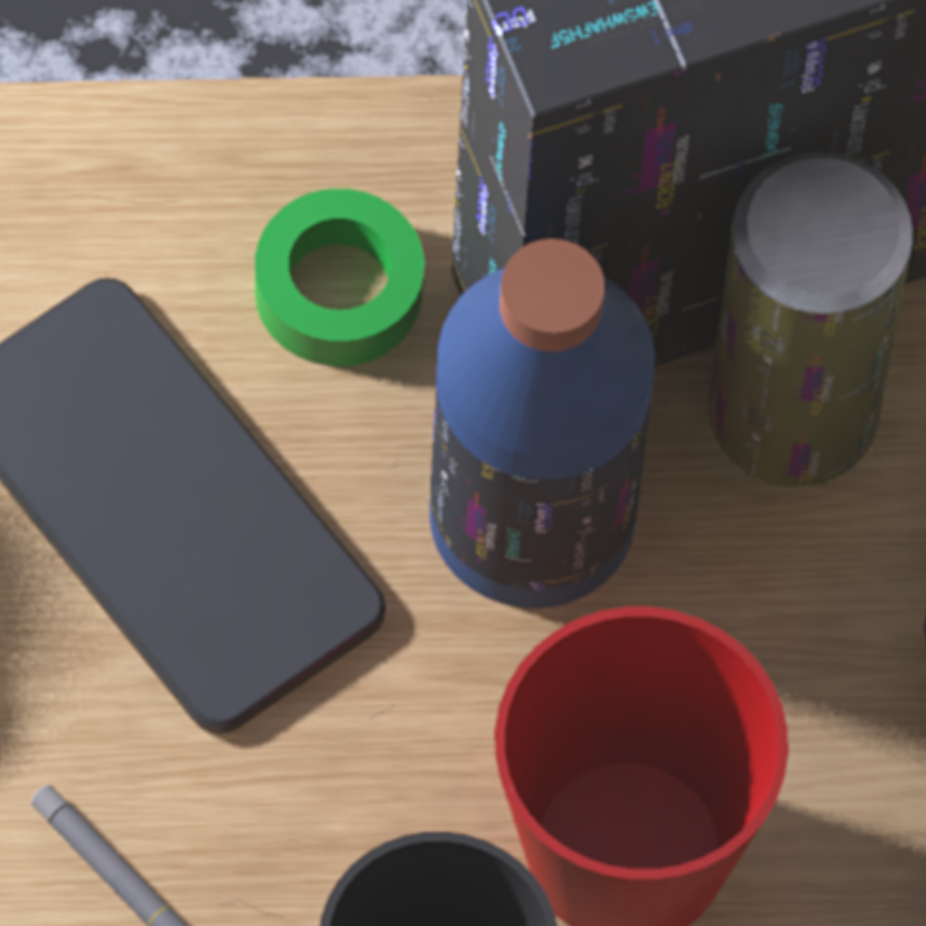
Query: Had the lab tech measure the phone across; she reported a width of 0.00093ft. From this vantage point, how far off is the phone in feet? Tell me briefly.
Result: Roughly 7.8ft.
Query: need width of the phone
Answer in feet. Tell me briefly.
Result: About 0.2ft, going by the photo. Is 0.00093ft a typo?
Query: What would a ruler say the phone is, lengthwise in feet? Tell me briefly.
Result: I make the phone about 0.5ft.
